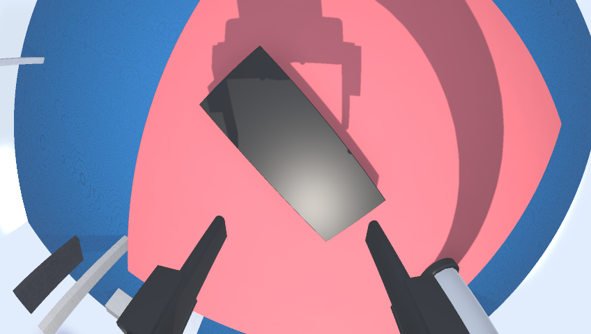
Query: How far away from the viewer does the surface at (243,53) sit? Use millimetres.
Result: 219 millimeters.
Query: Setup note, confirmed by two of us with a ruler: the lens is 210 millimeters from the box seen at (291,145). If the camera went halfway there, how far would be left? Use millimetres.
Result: 105 millimeters.
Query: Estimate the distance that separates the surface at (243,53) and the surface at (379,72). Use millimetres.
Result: 157 millimeters.
